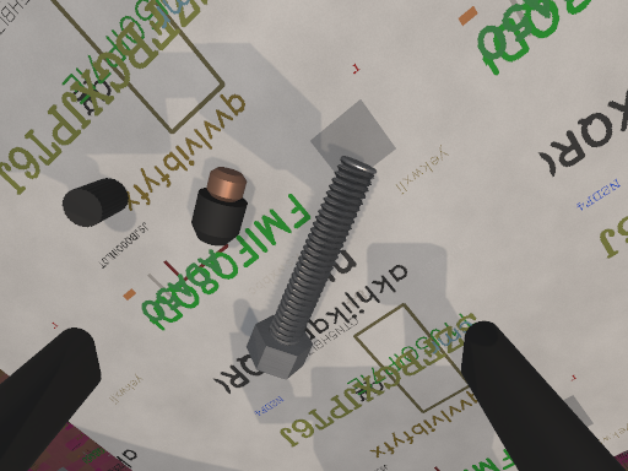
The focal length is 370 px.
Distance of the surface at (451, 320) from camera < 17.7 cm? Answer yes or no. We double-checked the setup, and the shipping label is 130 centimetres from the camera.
No.
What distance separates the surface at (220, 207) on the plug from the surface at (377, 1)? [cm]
12.1 cm.
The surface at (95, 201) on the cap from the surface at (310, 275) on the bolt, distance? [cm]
11.1 cm.
